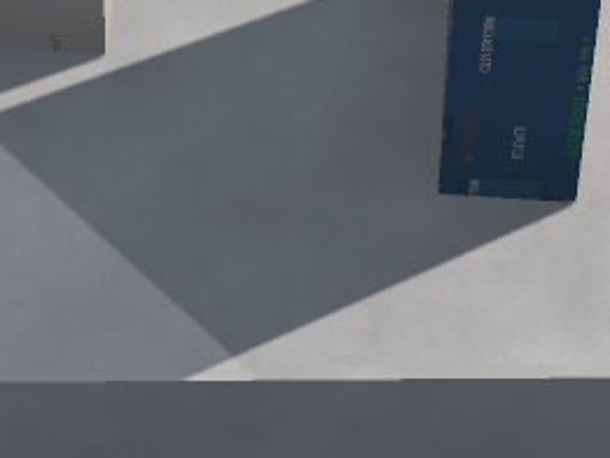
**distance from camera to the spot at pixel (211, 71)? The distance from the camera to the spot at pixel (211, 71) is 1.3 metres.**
1.3 metres.

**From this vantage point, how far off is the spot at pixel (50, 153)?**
1.3 metres.

